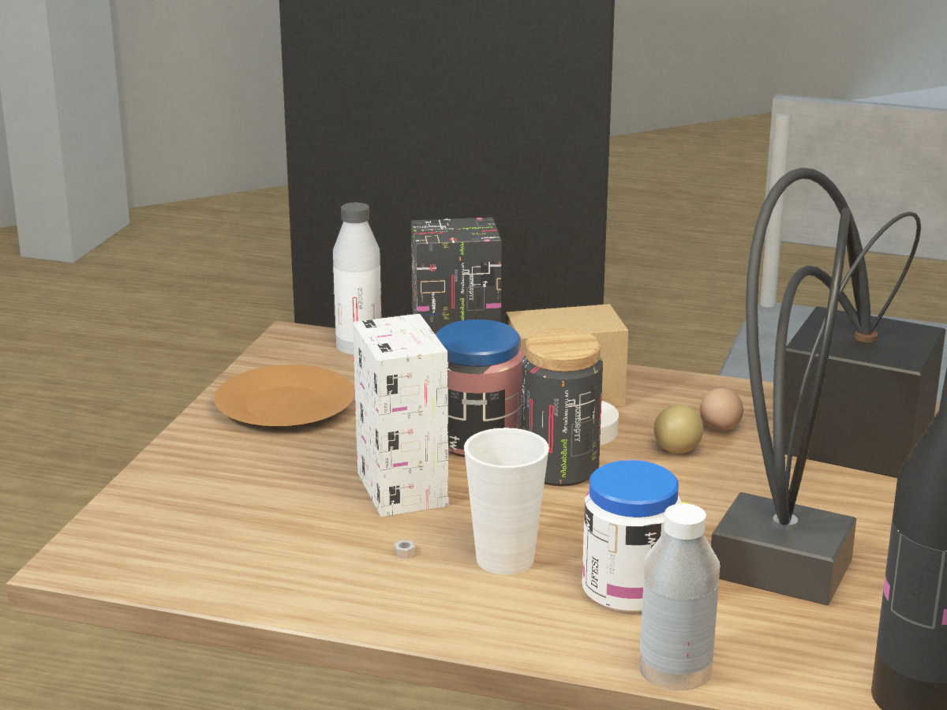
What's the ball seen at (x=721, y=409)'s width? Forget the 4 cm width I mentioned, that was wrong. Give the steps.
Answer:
Distance from the camera: about 161.2 cm
Endpoints: (700, 409), (743, 409)
Apparent span = 743 - 700 = 43 px
Focal length: about 1640 px
True span = distance from the camera * apparent span / focal length = 161.2 * 43 / 1640 = 4.2 cm
